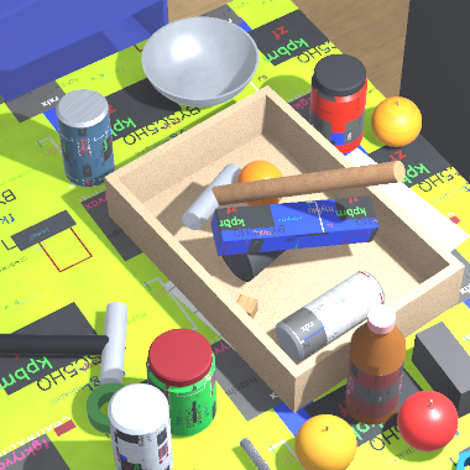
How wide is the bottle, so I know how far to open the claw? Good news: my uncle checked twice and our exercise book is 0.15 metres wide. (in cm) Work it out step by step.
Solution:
Distance from the camera ≈ 167.6 cm
Edge pixels: (349, 361), (402, 368)
Size in the image = √((402 - 349)² + (368 - 361)²) = 53 px
Focal length ≈ 1510 px
True size = distance from the camera × size in the image / focal length = 167.6 × 53 / 1510 = 5.9 cm
